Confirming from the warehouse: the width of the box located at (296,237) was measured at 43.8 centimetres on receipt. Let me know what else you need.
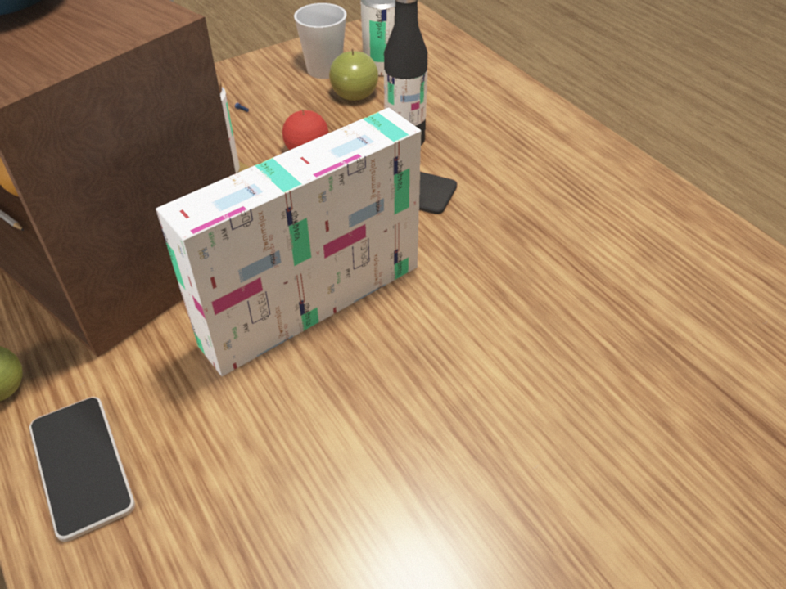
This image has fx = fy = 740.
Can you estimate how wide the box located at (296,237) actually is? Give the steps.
Real size = 43.8 cm (your figure)
There's nothing to calculate: the width is 43.8 cm.
